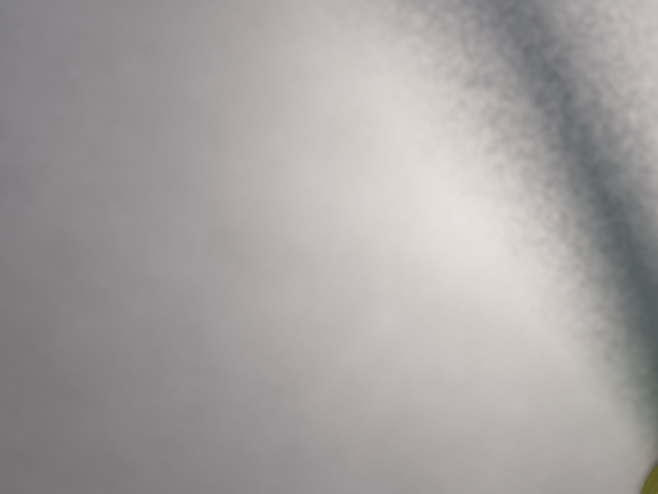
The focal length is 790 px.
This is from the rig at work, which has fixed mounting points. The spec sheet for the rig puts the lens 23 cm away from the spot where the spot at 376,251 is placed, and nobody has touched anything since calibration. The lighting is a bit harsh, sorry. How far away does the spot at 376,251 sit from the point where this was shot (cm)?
23 cm
